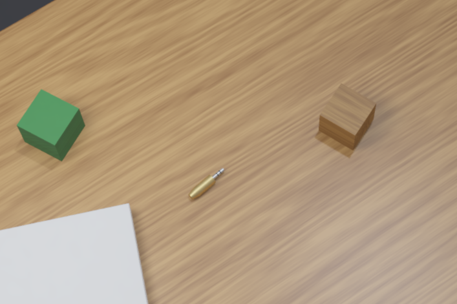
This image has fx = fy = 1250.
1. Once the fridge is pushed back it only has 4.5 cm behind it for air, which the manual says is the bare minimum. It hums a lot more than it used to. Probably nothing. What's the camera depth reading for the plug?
Roughly 116.9 cm.
